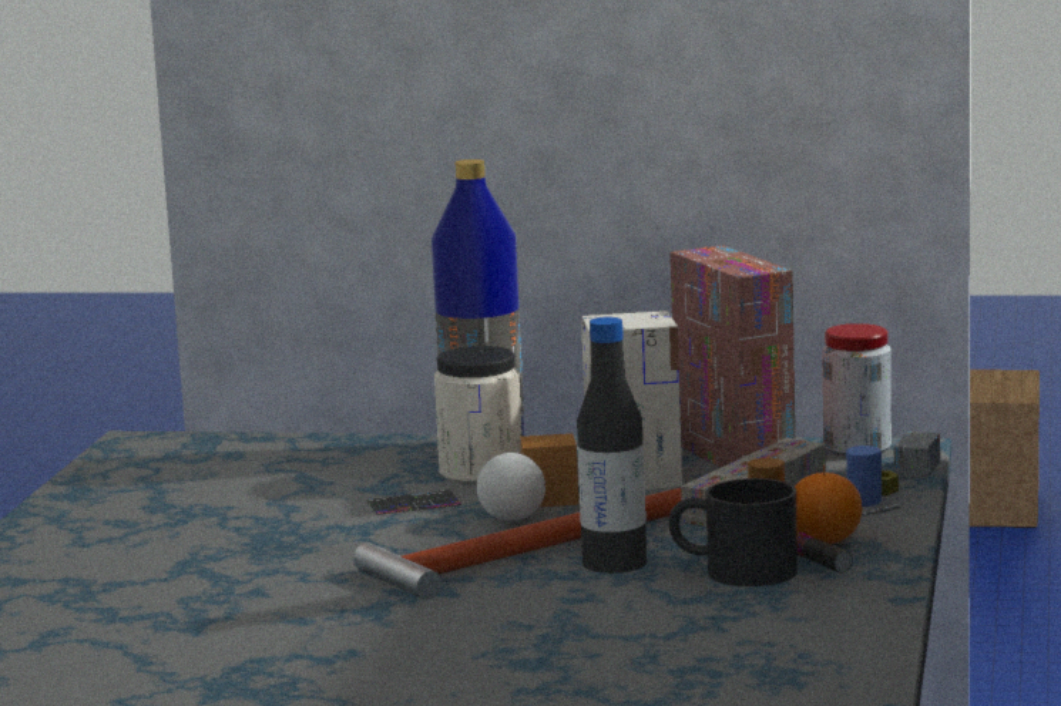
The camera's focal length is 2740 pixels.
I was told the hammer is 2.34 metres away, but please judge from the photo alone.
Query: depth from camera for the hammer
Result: 2.54 metres
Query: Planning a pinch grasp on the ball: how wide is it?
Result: 0.06 metres
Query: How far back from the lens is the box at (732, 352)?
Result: 2.77 metres
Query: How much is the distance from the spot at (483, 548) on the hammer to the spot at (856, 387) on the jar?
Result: 0.49 metres
